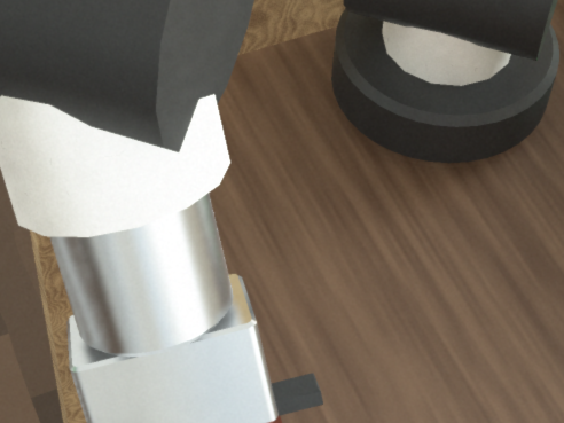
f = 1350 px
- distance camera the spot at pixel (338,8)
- 83.3cm
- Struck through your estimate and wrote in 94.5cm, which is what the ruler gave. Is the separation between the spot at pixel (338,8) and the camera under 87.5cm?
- nope
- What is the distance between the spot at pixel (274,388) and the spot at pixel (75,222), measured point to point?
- 11.8cm
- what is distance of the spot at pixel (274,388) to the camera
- 50.1cm
